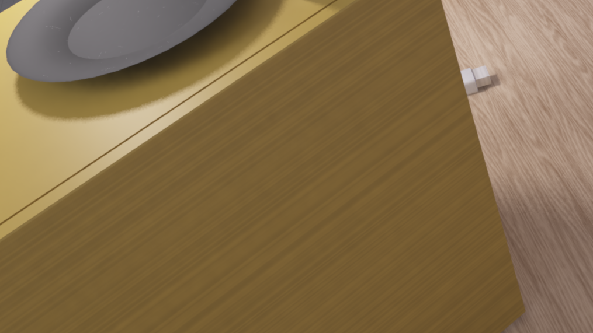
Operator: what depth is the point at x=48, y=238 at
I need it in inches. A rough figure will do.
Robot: 21 in
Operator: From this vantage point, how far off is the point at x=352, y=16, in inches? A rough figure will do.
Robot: 24 in
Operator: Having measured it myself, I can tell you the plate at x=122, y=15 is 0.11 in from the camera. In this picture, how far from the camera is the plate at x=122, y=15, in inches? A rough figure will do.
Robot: I think there's been a mix-up: it looks like 27 in, not 0.11 in.
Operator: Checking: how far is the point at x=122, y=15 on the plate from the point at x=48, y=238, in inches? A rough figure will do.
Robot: 8 in
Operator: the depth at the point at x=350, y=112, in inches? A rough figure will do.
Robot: 25 in
